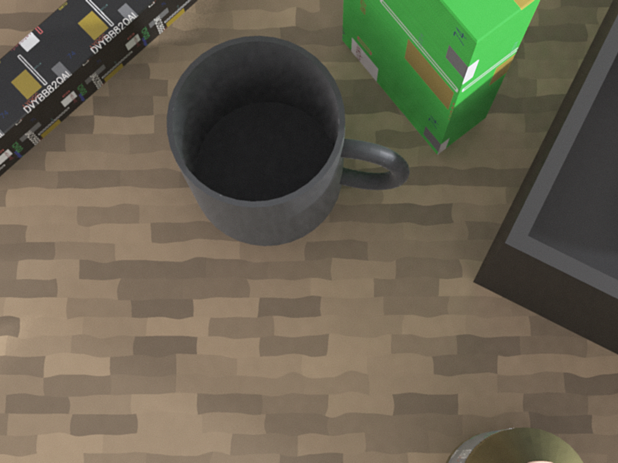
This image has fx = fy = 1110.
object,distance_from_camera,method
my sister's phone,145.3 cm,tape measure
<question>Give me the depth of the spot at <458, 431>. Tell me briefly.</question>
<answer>Maybe 62.4 cm.</answer>
